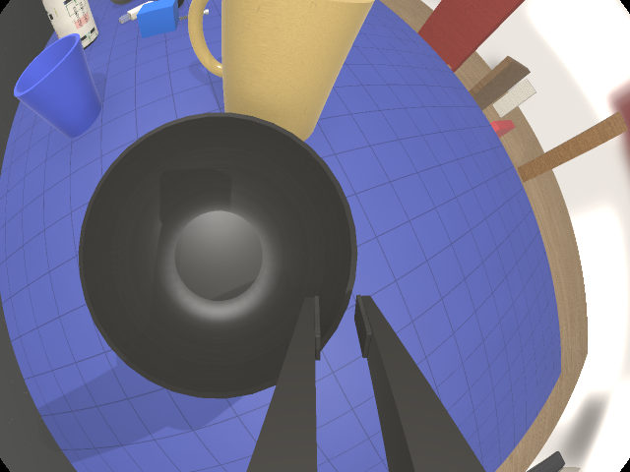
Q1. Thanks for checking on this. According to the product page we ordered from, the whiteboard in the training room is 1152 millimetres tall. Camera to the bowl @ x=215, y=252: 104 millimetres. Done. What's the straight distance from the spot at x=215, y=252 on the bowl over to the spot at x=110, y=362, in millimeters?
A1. 85 millimetres.

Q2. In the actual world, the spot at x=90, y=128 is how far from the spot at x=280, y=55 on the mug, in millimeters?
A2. 143 millimetres.

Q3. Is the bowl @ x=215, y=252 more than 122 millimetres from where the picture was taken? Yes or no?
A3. No.

